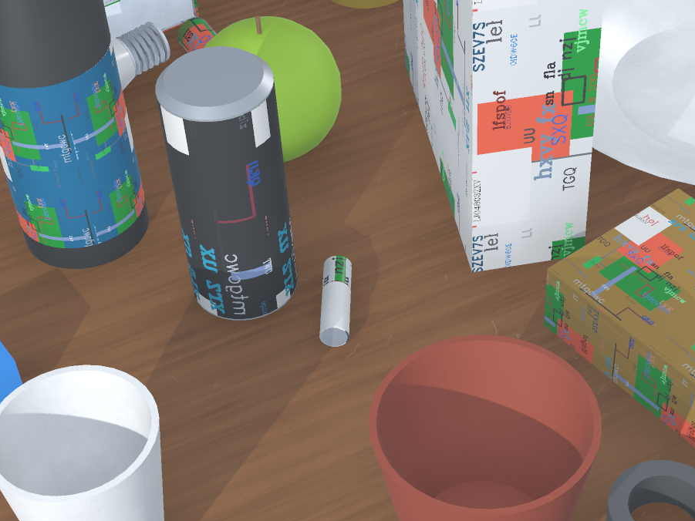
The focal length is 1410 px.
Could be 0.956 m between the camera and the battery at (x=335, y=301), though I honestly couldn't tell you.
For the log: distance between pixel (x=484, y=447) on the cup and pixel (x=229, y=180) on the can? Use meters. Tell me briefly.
Roughly 0.165 m in a straight line.

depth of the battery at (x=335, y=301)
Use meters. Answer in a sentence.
I'd estimate 0.689 m.

